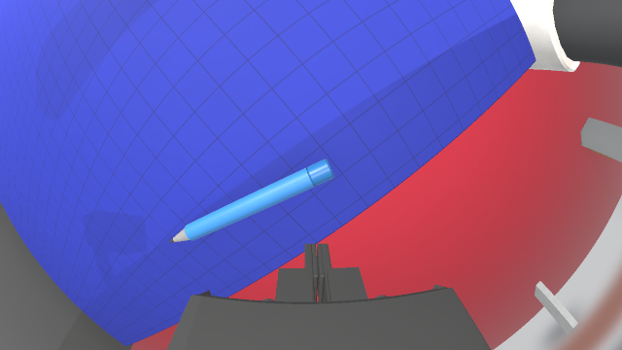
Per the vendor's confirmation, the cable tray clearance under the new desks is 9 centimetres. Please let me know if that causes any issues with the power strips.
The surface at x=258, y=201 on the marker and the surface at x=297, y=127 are 5 centimetres apart.
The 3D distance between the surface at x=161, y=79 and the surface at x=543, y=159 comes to 177 centimetres.
